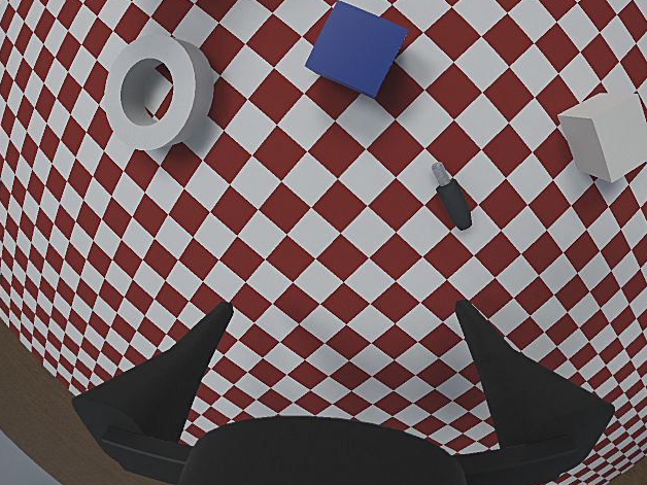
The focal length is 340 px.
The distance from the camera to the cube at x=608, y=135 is 10.2cm.
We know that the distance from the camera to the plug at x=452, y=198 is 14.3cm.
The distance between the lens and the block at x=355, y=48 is 11cm.
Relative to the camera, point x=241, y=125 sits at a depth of 15.4cm.
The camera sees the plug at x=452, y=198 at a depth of 14.3cm.
